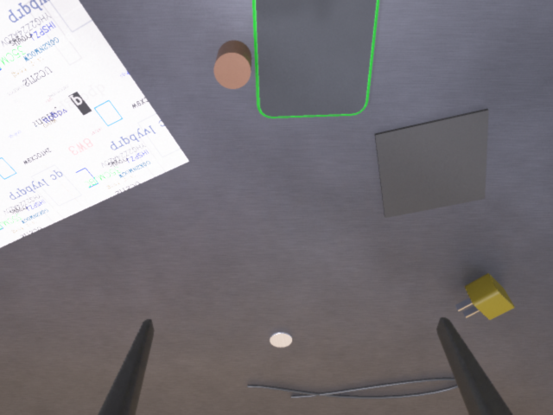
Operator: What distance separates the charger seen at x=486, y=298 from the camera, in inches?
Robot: The depth is 15.4 inches.
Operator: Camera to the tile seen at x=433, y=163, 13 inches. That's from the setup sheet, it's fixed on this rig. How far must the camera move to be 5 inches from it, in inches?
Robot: That comes to 8 inches.
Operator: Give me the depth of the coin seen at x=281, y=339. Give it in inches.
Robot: 17.6 inches.
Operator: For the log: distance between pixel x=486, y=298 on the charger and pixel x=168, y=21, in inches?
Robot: Straight line: 12.9 inches.
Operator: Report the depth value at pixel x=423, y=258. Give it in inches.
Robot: The camera is 15.3 inches from pixel x=423, y=258.
